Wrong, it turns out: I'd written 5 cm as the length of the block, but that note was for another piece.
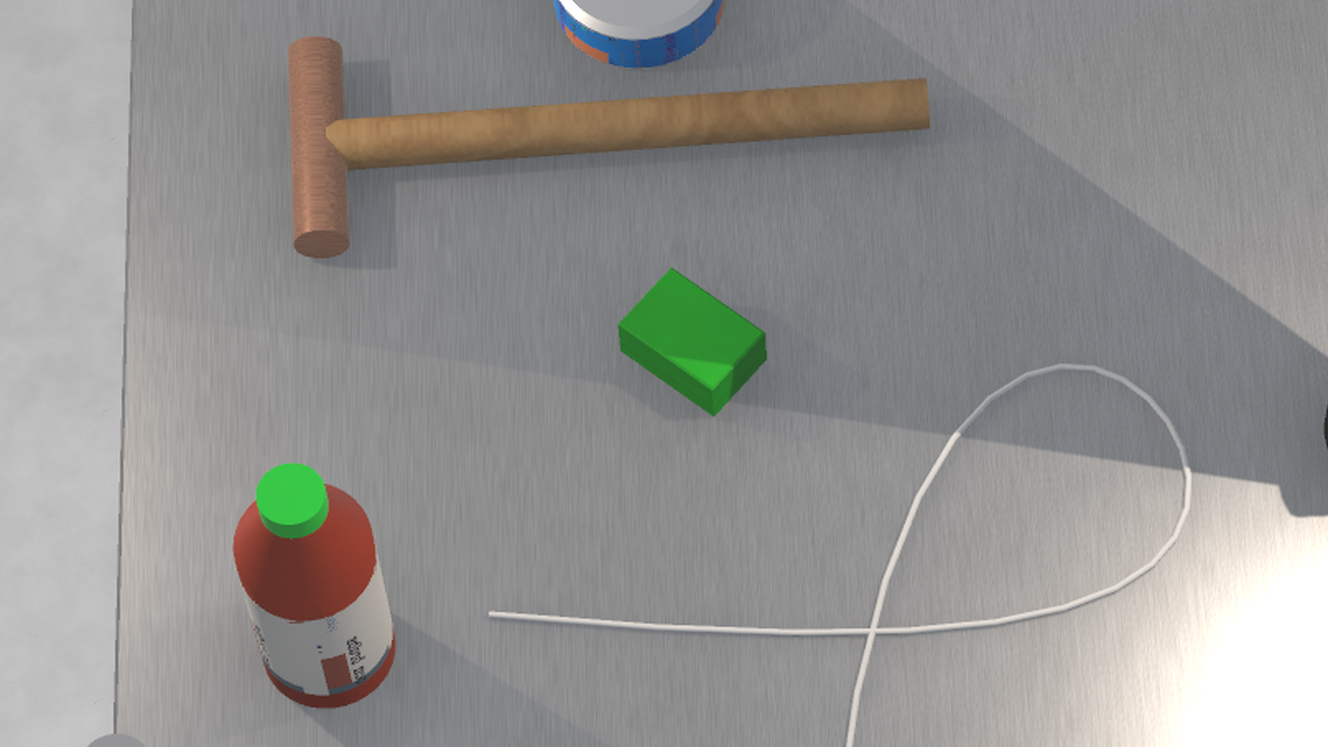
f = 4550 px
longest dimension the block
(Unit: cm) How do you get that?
Depth ≈ 214.5 cm
Edge pixels: (637, 302), (746, 379)
Size in pixels = √((746 - 637)² + (379 - 302)²) = 133 px
Real size = depth · size in pixels / focal length = 214.5 · 133 / 4550 = 6.3 cm
